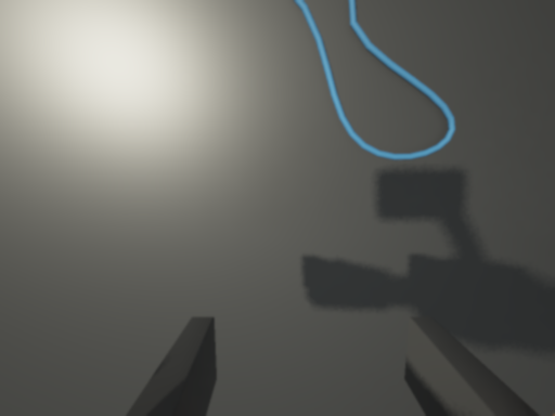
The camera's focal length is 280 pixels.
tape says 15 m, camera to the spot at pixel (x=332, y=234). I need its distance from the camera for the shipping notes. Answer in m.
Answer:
It looks closer to 0.186 m, so I'd double-check that 15 m.
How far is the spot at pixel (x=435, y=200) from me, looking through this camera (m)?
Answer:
It's 0.183 m away.
